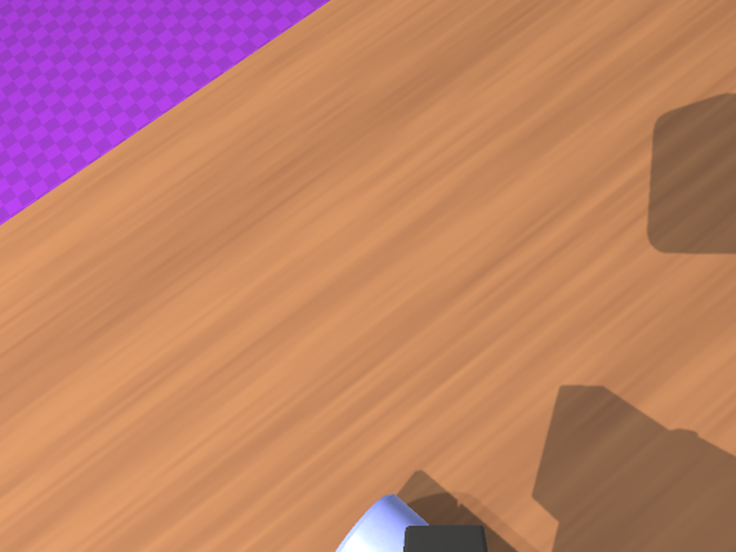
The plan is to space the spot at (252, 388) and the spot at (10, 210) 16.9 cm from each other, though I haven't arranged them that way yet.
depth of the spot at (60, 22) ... 129.2 cm
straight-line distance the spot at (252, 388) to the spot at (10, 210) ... 114.6 cm
